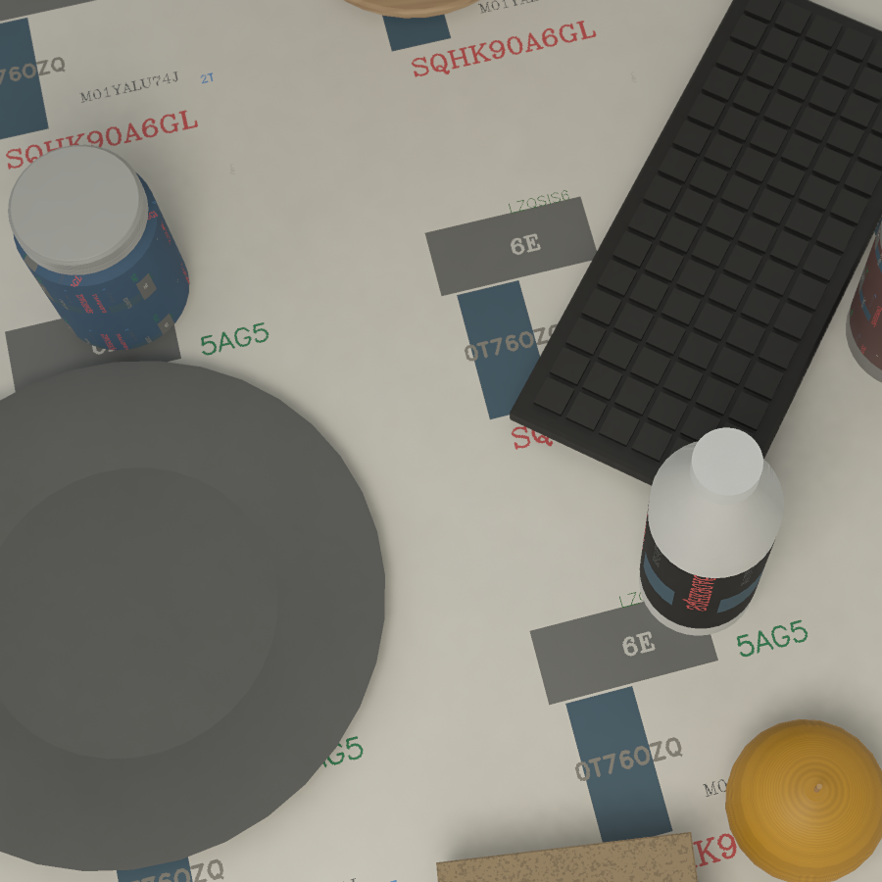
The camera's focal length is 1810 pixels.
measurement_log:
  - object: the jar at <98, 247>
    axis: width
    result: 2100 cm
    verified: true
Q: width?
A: 2100 cm can't be right. It looks like about 6.9 cm.
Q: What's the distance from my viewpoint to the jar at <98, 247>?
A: 87.3 cm
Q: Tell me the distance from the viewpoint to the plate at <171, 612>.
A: 91.9 cm
